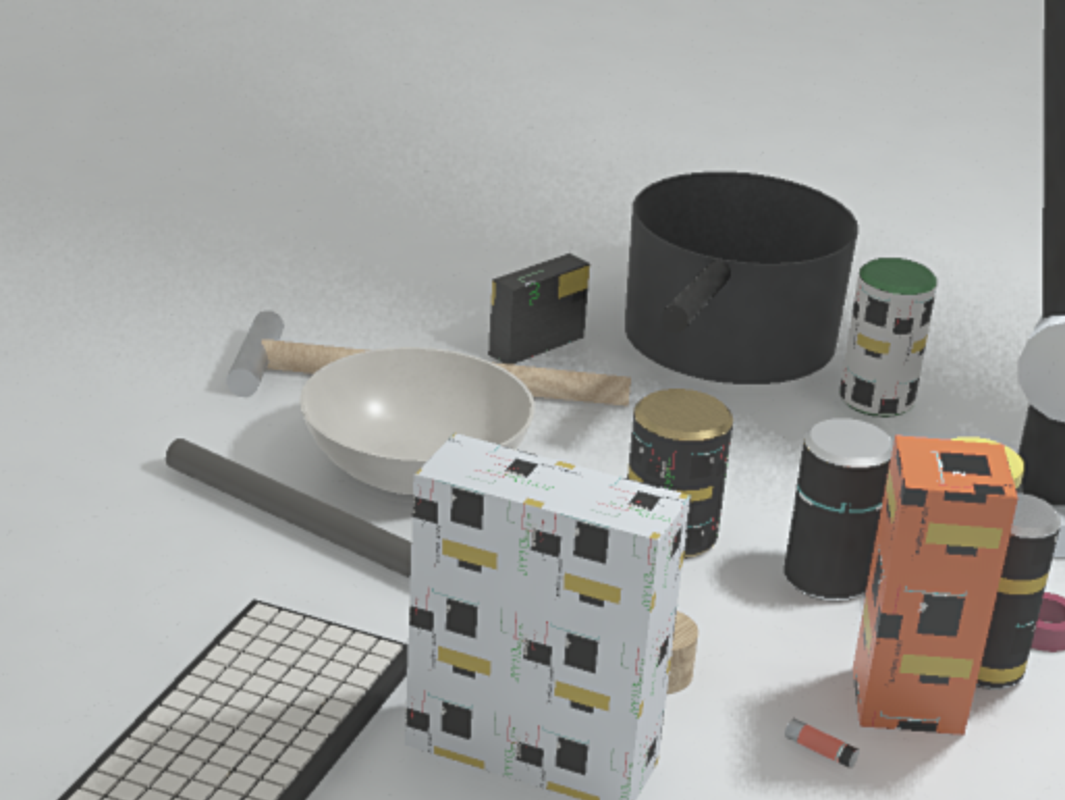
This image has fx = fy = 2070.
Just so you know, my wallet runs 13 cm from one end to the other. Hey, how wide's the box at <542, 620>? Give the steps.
Depth ≈ 128.1 cm
Edge pixels: (410, 608), (672, 640)
Size in pixels = √((672 − 410)² + (640 − 608)²) = 264 px
Real size = depth × size in pixels / focal length = 128.1 × 264 / 2070 = 16.3 cm
